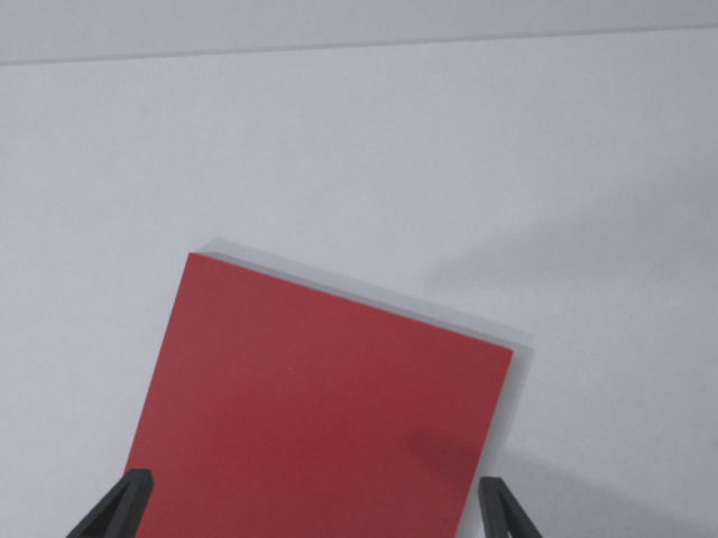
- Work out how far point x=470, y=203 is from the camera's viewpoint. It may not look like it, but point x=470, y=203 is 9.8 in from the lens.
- 9.8 in
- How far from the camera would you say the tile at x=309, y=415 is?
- 9.6 in
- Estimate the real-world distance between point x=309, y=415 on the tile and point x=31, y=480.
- 4.8 in
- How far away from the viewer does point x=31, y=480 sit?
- 9.9 in
